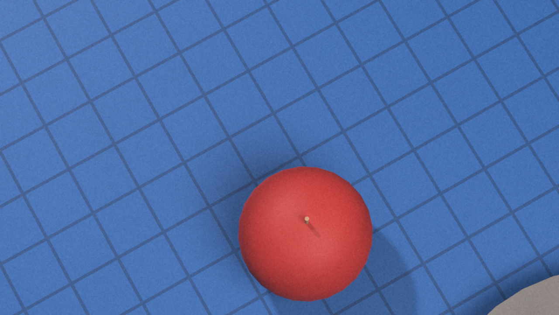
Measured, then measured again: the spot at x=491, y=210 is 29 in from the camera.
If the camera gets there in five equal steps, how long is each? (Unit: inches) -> 5.8 in
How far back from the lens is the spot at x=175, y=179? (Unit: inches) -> ~29.2 in
